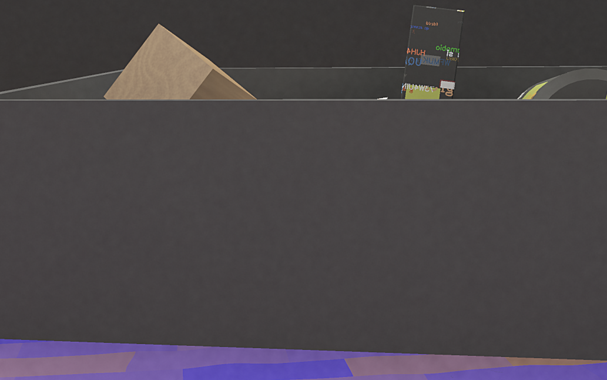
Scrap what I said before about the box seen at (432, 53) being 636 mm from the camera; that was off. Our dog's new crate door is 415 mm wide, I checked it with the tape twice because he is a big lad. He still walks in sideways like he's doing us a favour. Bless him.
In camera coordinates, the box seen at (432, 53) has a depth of 527 mm.
